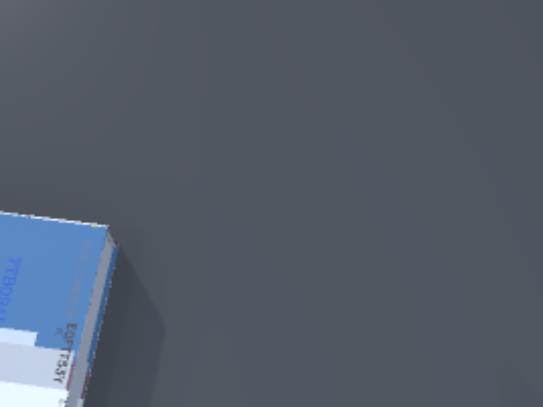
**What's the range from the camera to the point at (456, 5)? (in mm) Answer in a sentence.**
The point at (456, 5) is at a depth of 368 millimeters.

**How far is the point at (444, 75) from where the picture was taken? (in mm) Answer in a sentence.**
The distance from the camera to the point at (444, 75) is 355 millimeters.

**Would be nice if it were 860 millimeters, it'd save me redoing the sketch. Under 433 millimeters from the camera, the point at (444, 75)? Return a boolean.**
True

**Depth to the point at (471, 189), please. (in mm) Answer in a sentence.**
The depth of the point at (471, 189) is 337 millimeters.

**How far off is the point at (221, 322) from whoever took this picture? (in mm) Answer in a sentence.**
The z-distance from the camera to the point at (221, 322) is 321 millimeters.

